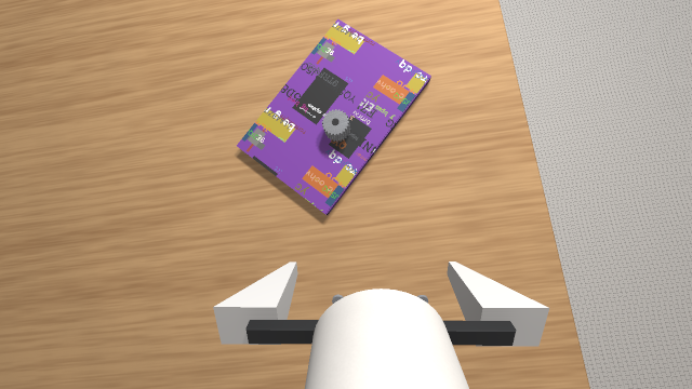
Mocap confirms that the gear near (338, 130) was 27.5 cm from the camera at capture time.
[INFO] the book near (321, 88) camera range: 30.4 cm
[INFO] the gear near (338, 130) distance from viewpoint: 27.5 cm
